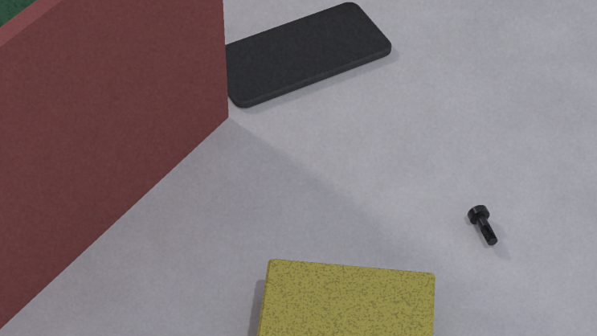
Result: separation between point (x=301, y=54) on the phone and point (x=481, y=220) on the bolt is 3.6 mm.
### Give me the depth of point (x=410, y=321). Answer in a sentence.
Its depth is about 805 mm.

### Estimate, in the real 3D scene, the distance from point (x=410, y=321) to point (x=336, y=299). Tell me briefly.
Approximately 50 mm.

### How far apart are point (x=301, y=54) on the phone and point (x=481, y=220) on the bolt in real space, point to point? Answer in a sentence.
I think there's been a mix-up: it looks like 218 mm, not 3.6 mm.

